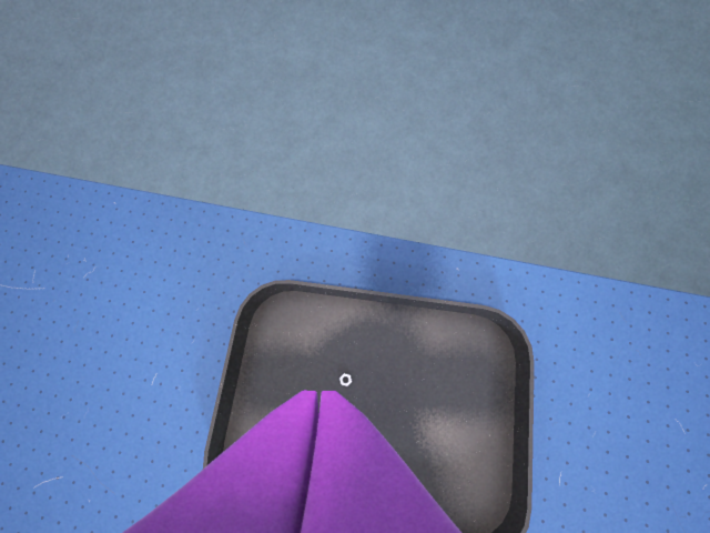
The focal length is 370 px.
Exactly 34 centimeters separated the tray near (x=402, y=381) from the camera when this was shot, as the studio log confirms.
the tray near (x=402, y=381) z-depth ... 34 centimeters
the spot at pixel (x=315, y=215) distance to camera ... 117.1 centimeters
